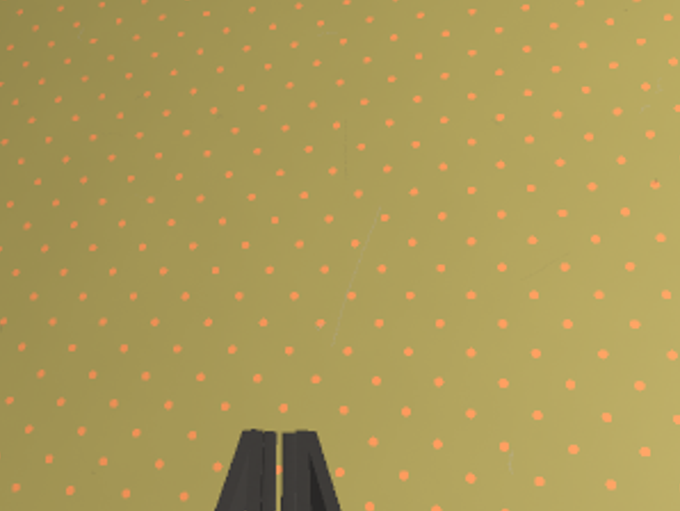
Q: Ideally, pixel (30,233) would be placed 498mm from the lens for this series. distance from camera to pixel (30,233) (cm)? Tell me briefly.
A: Approximately 41.2 cm.
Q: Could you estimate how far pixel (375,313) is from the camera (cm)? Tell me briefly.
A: Close to 36.8 cm.
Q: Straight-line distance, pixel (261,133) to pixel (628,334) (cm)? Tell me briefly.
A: They're about 17 cm apart.
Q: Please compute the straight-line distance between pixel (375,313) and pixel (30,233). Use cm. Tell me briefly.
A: Roughly 15.8 cm in a straight line.
